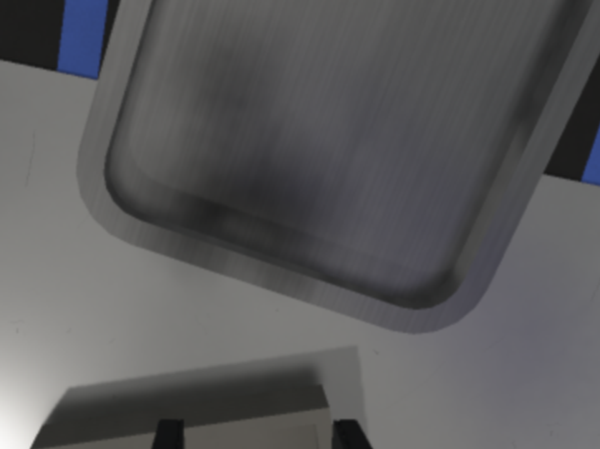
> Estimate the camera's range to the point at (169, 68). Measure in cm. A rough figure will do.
18 cm
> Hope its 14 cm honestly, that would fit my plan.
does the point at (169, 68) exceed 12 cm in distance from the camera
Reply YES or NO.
YES
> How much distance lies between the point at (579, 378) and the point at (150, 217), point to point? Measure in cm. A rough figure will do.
14 cm
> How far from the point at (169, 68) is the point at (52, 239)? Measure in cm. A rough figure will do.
6 cm
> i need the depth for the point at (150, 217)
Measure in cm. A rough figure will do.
19 cm
